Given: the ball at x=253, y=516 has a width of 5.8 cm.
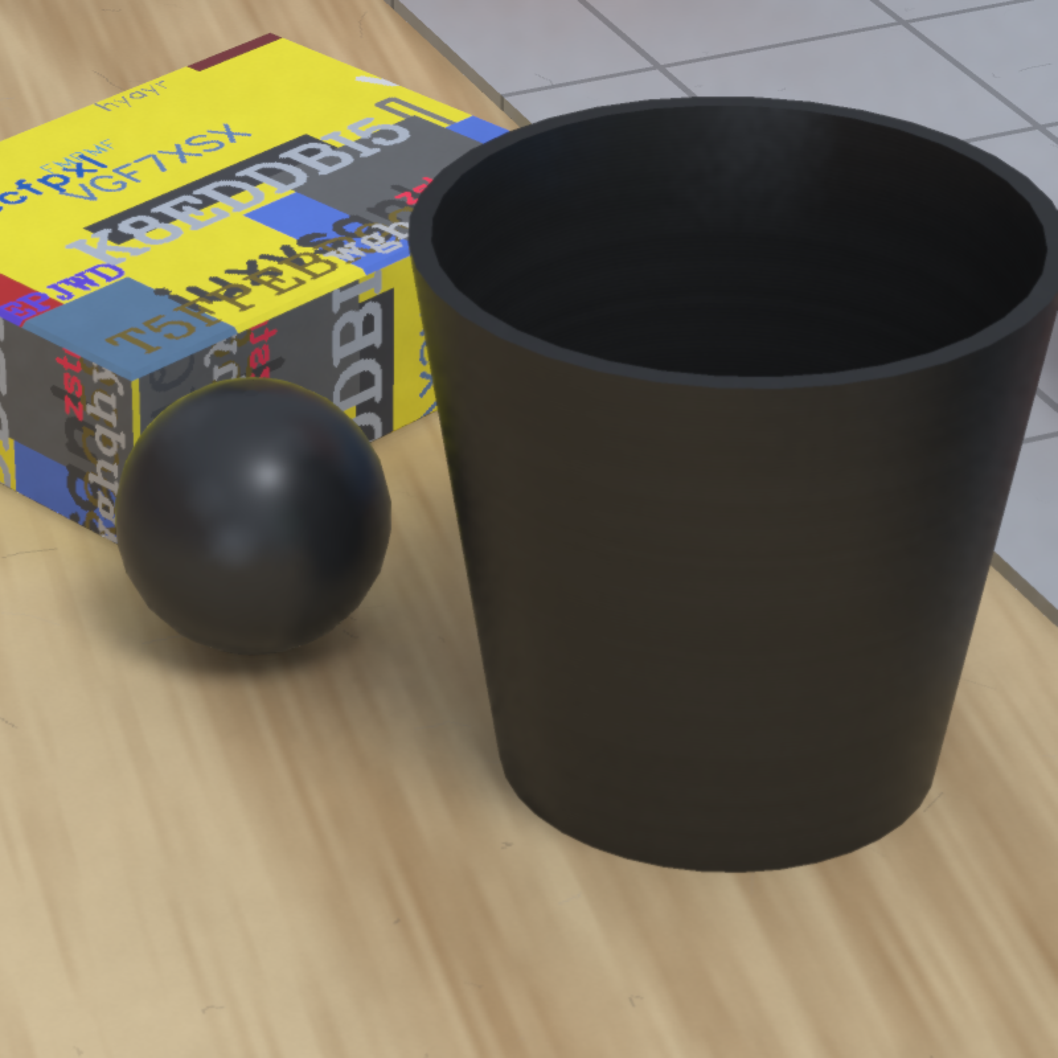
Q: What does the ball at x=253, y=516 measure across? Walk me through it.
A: Actual size ≈ 5.8 cm (as stated)
So the width is 5.8 cm.
